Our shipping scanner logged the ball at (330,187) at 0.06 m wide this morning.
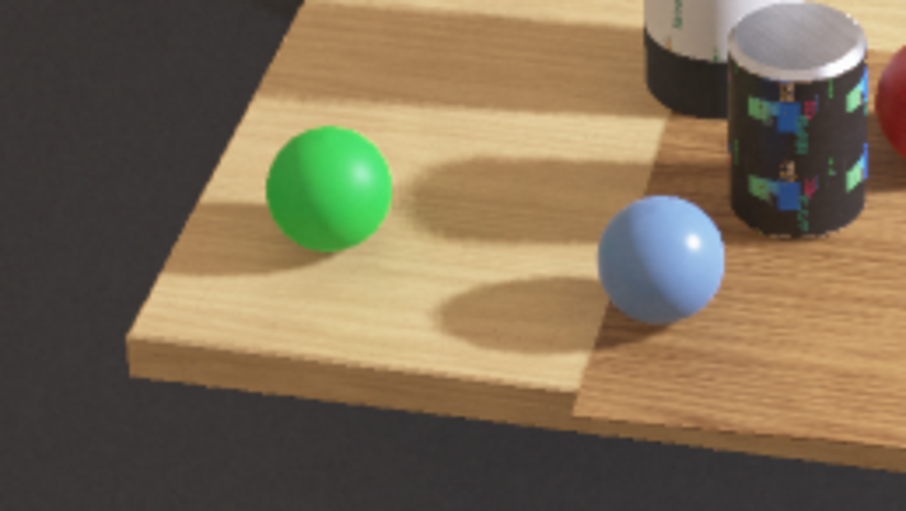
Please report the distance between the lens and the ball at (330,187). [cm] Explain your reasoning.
Real size = 6.0 cm (your figure)
Edge pixels: (267, 189), (390, 189)
Apparent size = 390 - 267 = 123 px
Focal length ≈ 5210 px
Distance from the camera = focal length × real size / apparent size = 5210 × 6.0 / 123 = 254.1 cm
